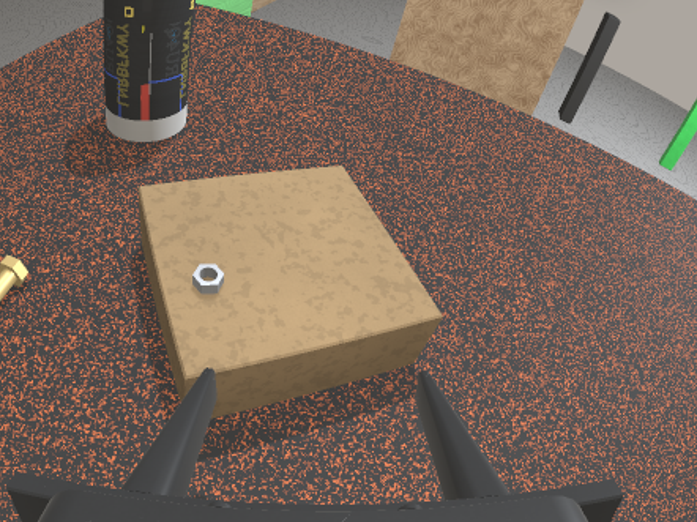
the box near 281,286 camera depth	179 millimetres.
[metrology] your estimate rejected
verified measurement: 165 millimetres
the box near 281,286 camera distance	165 millimetres.
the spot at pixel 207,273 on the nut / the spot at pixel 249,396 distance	43 millimetres.
